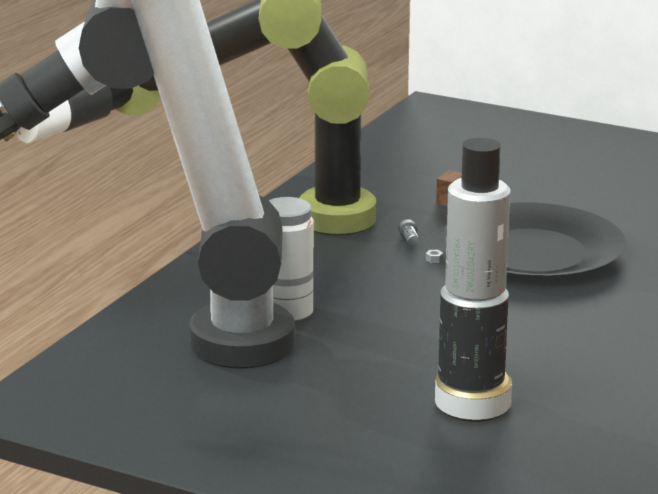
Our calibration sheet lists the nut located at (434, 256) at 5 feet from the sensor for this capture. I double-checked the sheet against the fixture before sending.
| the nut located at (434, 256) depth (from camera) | 5 feet |
